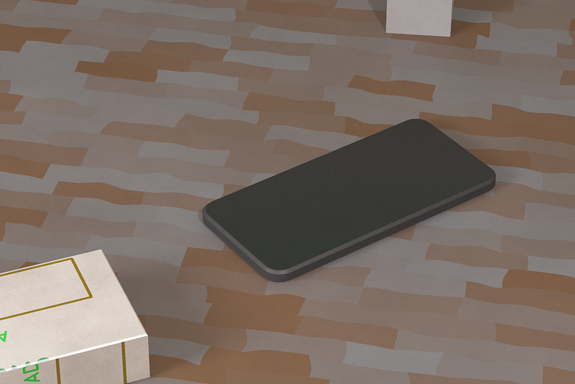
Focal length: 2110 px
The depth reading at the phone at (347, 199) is 1.171 m.
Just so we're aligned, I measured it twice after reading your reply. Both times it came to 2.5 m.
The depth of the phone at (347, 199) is 2.5 m.
